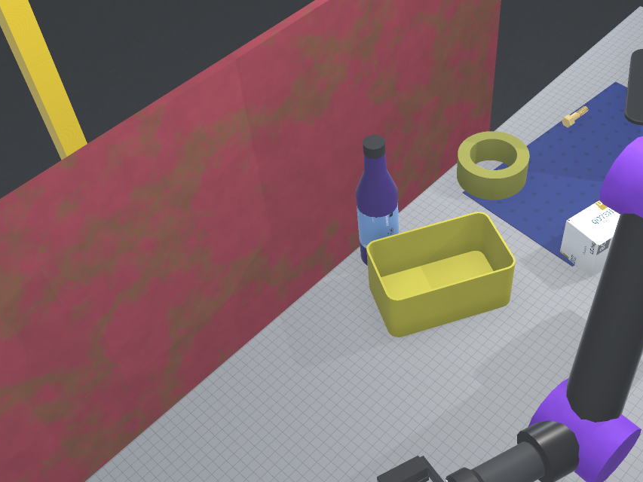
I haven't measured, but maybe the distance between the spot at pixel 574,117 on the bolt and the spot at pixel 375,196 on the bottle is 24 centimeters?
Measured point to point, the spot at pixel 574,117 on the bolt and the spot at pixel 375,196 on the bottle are 49 centimeters apart.
